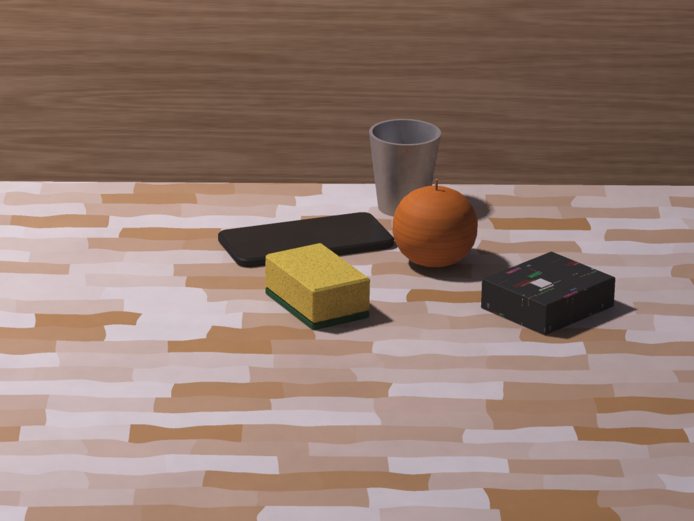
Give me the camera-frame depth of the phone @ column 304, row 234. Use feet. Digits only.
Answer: 9.2
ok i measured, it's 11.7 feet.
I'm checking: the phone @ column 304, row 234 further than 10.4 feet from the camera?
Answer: yes
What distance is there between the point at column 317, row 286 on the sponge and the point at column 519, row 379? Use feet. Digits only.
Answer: 0.8
